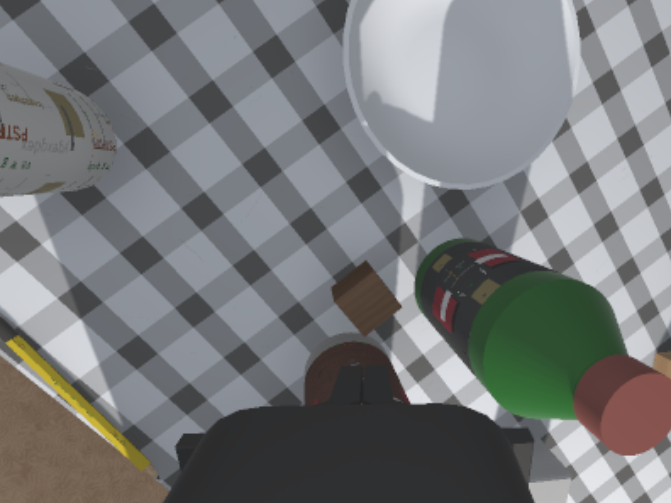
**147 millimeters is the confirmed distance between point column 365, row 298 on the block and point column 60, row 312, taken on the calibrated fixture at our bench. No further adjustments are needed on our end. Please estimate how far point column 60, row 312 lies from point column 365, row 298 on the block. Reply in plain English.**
It comes to 147 millimeters.

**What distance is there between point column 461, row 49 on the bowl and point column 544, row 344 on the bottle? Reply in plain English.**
Straight line: 151 millimeters.

